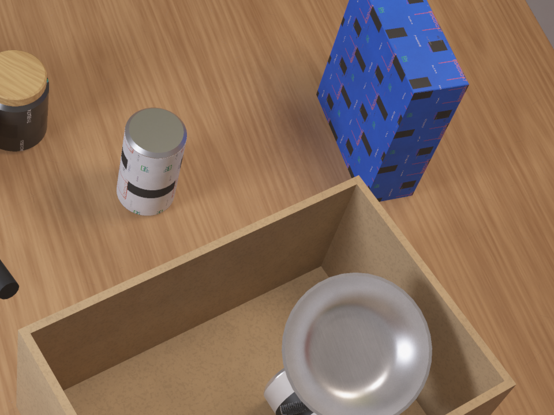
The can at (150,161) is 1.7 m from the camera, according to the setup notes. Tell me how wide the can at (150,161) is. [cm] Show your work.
Distance = 170.0 cm (as stated)
Opposite edges: (120, 157), (180, 166)
Apparent size = √((180 − 120)² + (166 − 157)²) = 61 px
Focal length ≈ 1220 px
Actual size = distance × apparent size ÷ focal length = 170.0 × 61 ÷ 1220 = 8.5 cm
